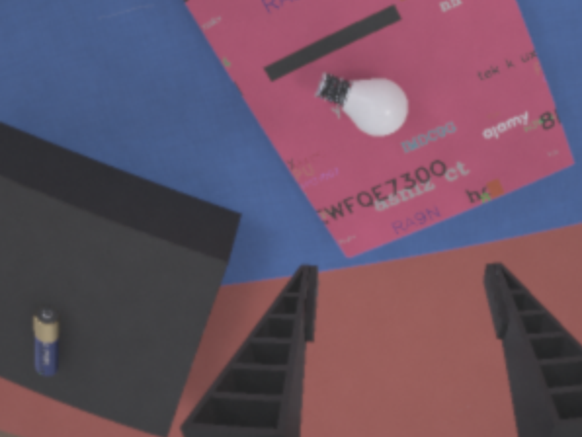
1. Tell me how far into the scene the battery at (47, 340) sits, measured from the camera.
301 millimetres
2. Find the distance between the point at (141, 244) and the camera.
269 millimetres
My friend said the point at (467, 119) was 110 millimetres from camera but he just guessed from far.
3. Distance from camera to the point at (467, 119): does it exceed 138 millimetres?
Yes
